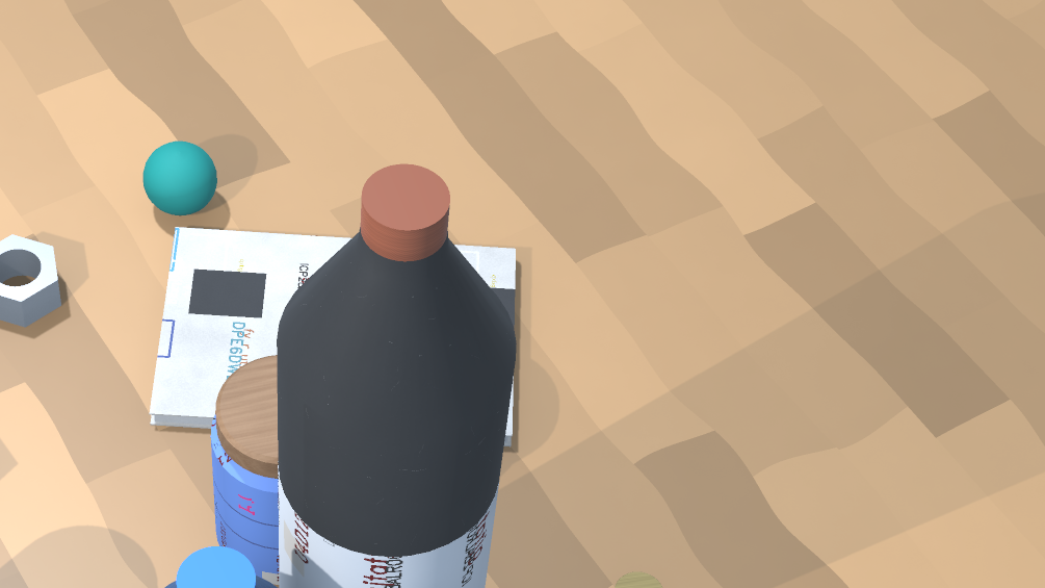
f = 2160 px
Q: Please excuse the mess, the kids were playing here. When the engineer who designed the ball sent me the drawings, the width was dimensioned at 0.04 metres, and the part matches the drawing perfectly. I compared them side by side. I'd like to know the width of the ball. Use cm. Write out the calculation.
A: Real span = 4.0 cm (as stated)
So the width is 4.0 cm.
